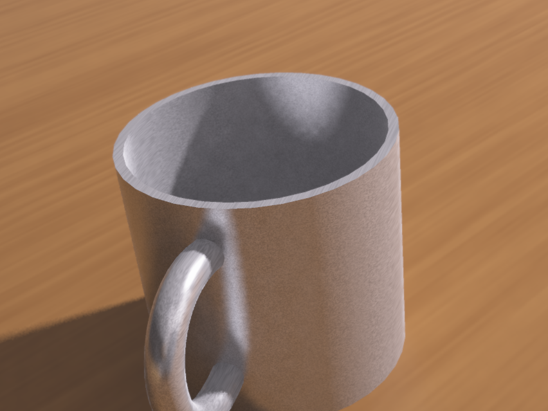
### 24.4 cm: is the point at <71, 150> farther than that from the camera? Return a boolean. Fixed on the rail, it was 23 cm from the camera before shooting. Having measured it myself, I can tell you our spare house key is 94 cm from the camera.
False.

